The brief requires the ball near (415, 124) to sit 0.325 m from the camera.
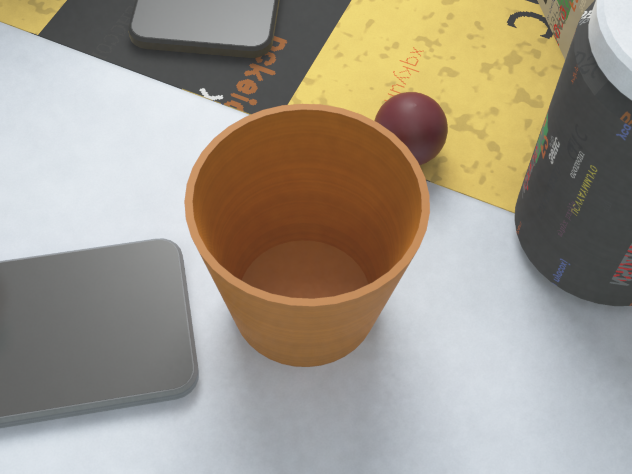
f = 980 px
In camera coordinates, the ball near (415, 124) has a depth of 0.44 m.
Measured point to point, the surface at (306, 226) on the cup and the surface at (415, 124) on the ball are 0.068 m apart.
